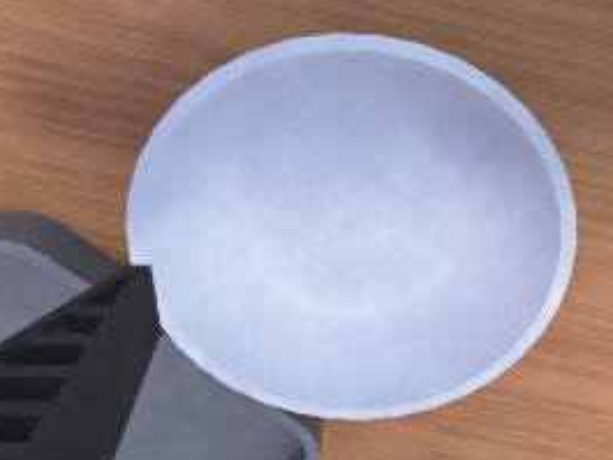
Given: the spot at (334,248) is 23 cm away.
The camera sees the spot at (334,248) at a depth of 23 cm.
